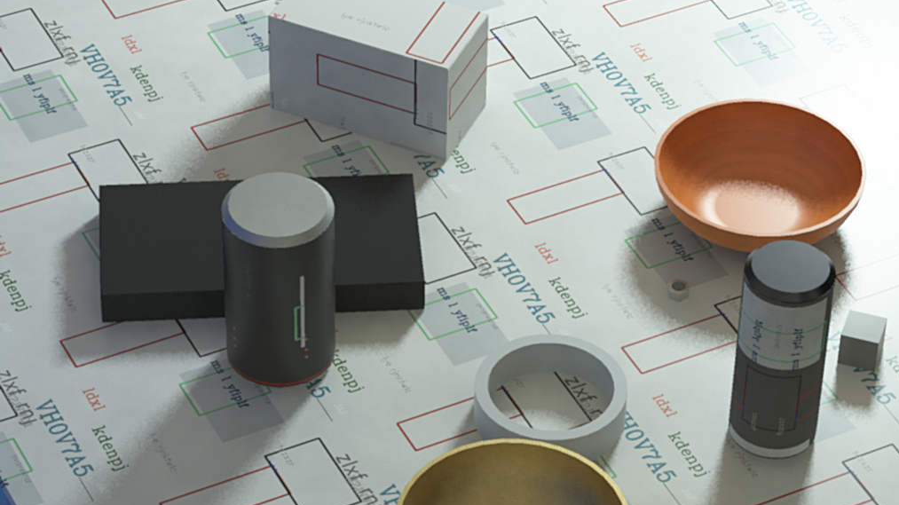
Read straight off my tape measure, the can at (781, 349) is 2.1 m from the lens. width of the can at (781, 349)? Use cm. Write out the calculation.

Depth = 210.0 cm, as given
Opposite edges: (737, 345), (825, 354)
Apparent size = sqrt((825 - 737)^2 + (354 - 345)^2) = 88 px
Focal length ≈ 3450 px
Actual size = depth * apparent size / focal length = 210.0 * 88 / 3450 = 5.4 cm
